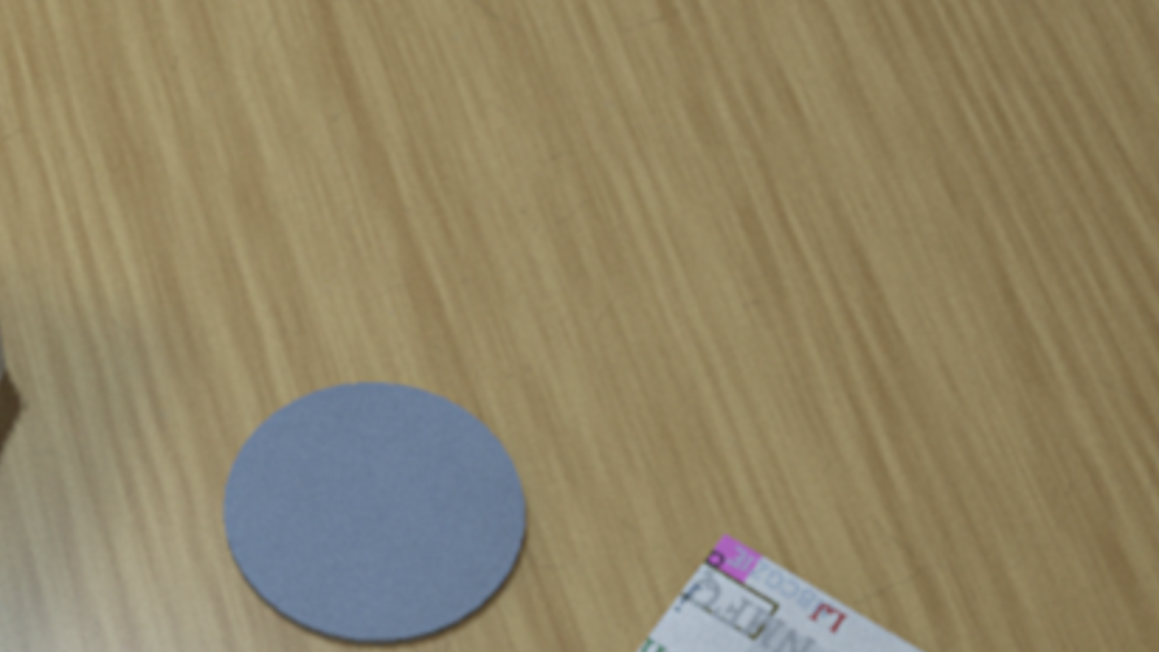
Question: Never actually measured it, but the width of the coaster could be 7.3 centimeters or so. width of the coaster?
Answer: 9.5 centimeters

